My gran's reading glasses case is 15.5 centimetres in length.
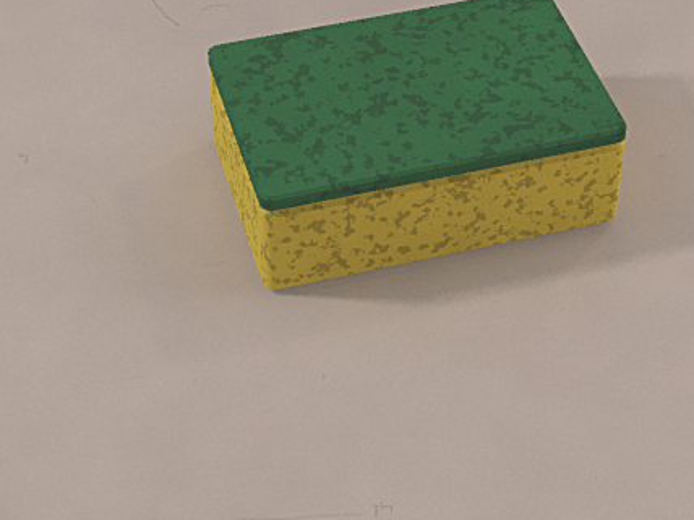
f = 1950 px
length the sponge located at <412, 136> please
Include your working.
Distance from the camera ≈ 60.3 cm
Endpoints: (223, 171), (606, 93)
Apparent size = √((606 - 223)² + (171 - 93)²) = 391 px
Real size = distance from the camera × apparent size / focal length = 60.3 × 391 / 1950 = 12.1 cm
